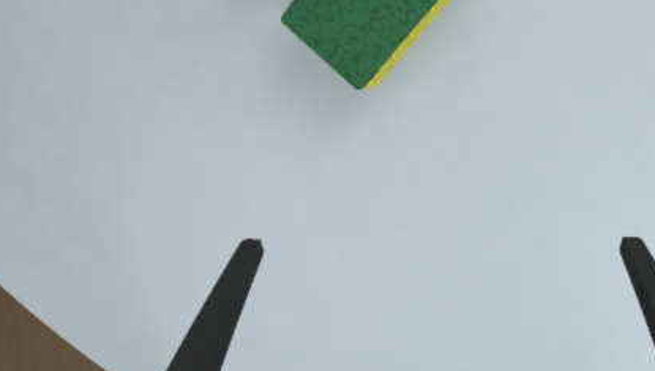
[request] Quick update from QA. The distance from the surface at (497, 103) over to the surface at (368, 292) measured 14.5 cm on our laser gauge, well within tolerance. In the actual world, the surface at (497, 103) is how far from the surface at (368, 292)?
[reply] 14.5 cm.
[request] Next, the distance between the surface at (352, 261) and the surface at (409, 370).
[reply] About 8.7 cm.
